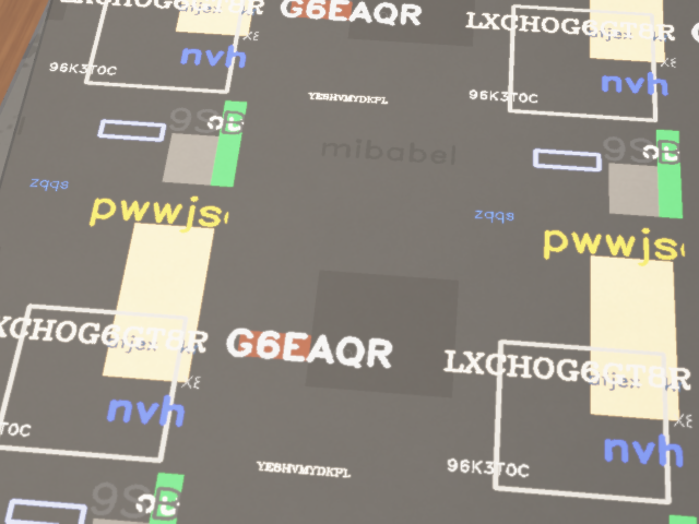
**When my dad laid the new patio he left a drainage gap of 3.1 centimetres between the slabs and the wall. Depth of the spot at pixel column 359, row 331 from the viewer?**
27.6 centimetres.

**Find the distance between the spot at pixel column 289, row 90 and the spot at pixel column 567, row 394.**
Close to 8.3 centimetres.

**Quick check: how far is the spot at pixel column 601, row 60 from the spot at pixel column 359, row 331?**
I get 7.9 centimetres.

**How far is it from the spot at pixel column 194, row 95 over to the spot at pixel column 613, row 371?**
Roughly 9.6 centimetres.

